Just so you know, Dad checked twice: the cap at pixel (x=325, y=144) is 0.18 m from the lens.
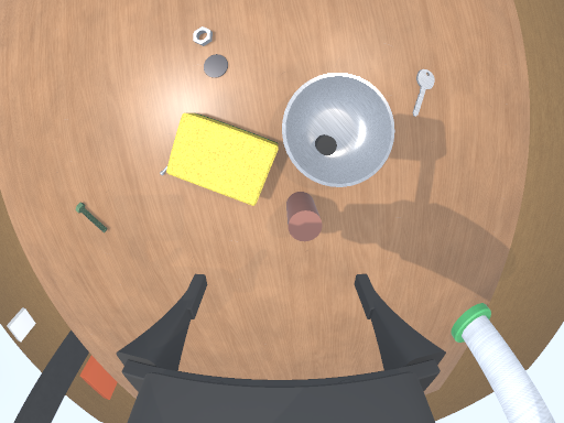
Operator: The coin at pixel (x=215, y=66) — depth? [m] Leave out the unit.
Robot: 0.168
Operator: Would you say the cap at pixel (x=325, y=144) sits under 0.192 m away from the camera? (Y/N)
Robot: Y
